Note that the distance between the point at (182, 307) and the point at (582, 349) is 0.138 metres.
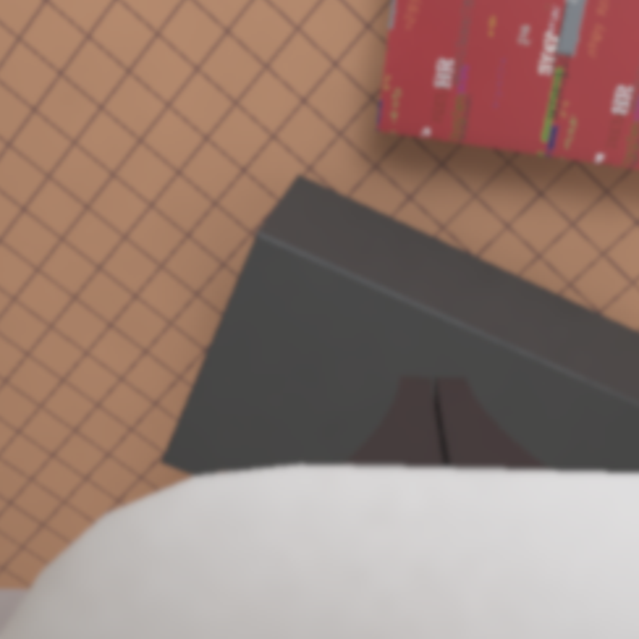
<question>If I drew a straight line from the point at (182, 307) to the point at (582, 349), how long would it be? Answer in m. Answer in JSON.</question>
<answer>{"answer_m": 0.138}</answer>
